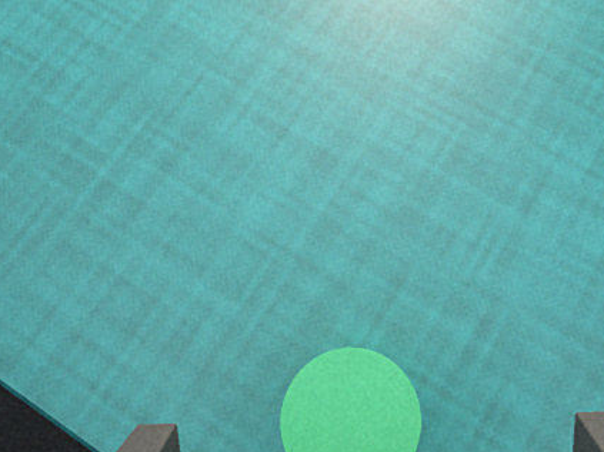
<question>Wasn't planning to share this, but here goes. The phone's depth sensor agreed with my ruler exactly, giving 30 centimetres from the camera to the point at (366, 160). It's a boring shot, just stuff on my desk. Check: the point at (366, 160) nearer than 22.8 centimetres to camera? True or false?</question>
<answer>false</answer>
